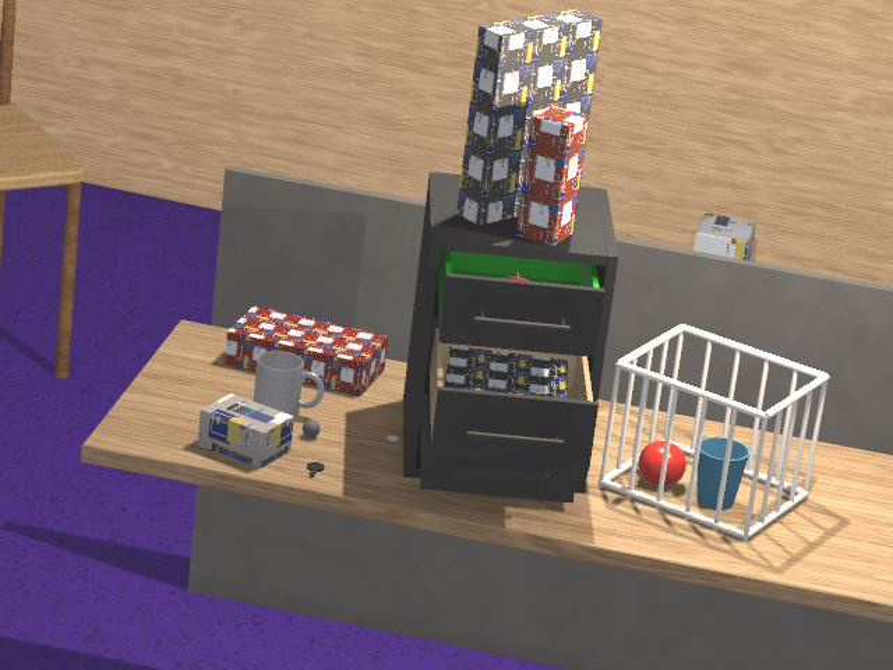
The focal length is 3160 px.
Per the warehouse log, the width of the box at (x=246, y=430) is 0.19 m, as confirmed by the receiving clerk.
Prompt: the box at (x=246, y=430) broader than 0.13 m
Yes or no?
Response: Yes.

